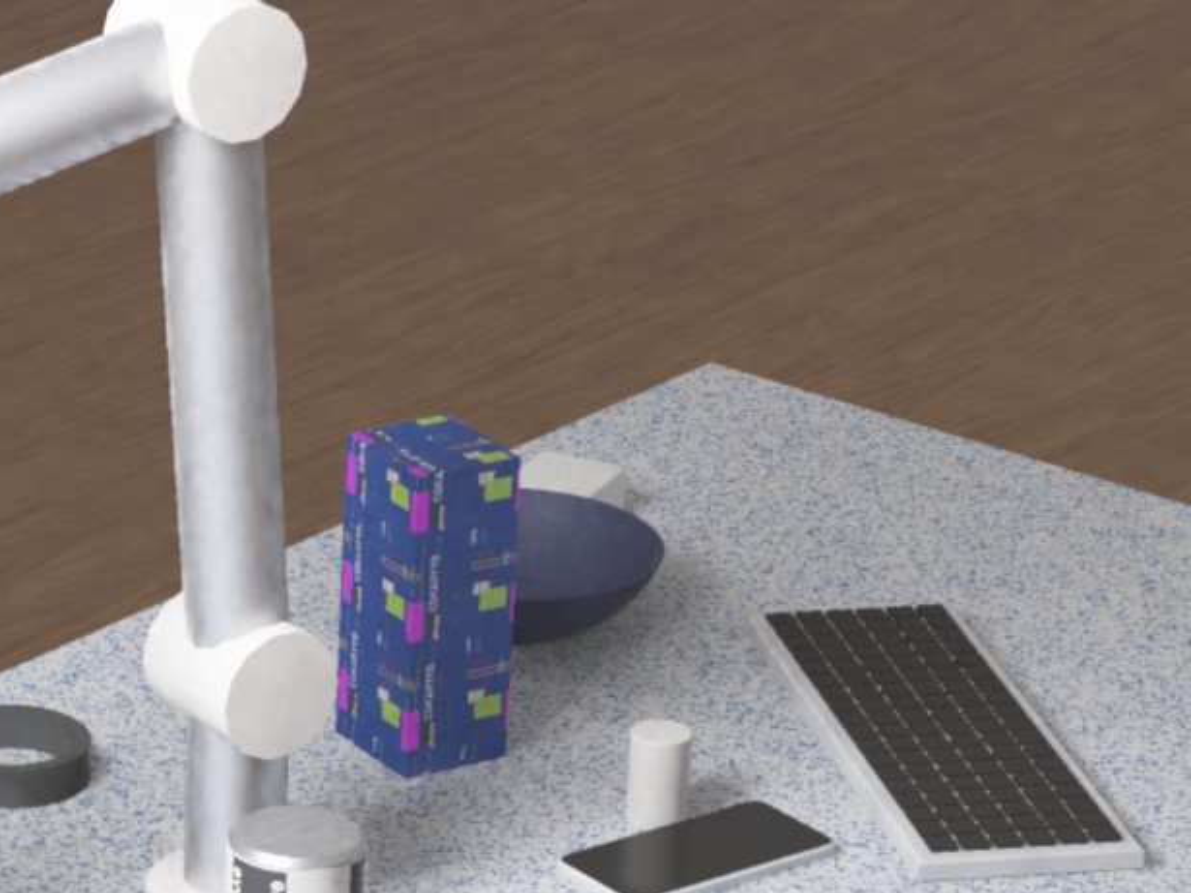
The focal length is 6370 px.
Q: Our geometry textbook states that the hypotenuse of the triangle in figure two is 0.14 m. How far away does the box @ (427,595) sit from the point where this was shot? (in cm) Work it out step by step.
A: Physical size ≈ 20.6 cm
Edge pixels: (420, 776), (434, 418)
Apparent size = √((434 - 420)² + (776 - 418)²) = 358 px
Distance = focal length · physical size / apparent size = 6370 · 20.6 / 358 = 366.5 cm
